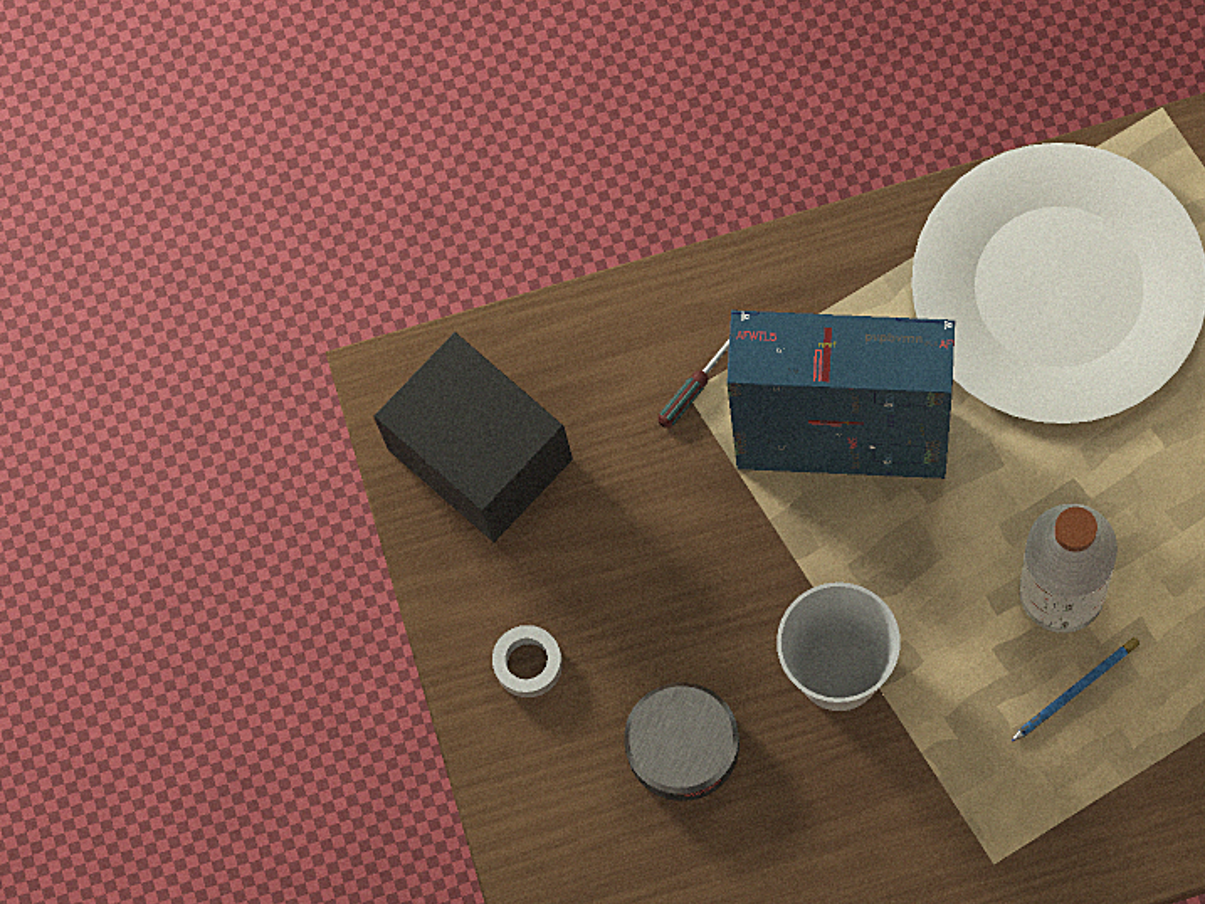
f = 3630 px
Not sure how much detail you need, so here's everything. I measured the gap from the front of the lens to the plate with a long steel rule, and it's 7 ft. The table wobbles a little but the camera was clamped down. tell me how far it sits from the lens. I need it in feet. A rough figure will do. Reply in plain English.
The plate has a depth from the camera of 7 ft.
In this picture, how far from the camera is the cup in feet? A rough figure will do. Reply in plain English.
The z-distance from the camera to the cup is 7 ft.
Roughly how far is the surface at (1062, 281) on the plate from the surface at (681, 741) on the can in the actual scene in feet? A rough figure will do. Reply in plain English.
In the real scene, the surface at (1062, 281) on the plate and the surface at (681, 741) on the can are separated by 1 ft, point to point.
